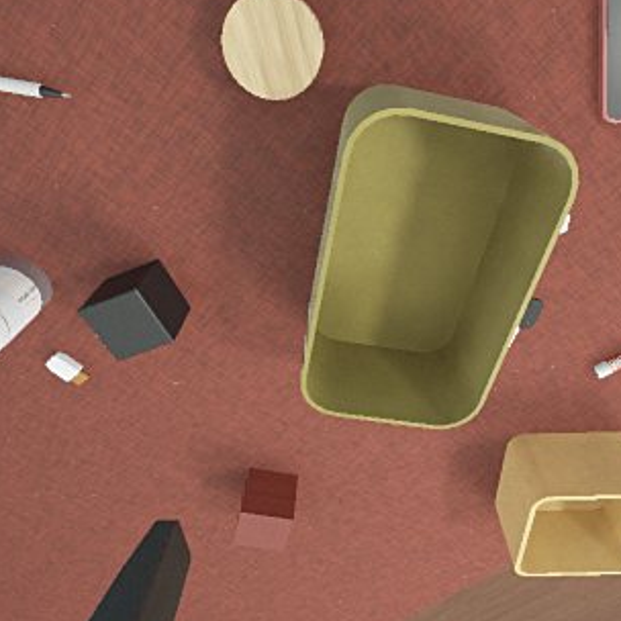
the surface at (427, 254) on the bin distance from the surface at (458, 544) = 363 mm
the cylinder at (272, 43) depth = 252 mm
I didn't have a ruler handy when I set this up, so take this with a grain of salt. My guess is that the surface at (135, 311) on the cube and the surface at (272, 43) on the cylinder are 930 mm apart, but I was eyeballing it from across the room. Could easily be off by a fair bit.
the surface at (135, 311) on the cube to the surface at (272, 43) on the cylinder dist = 188 mm
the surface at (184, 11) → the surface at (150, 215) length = 131 mm
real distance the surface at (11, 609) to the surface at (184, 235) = 564 mm
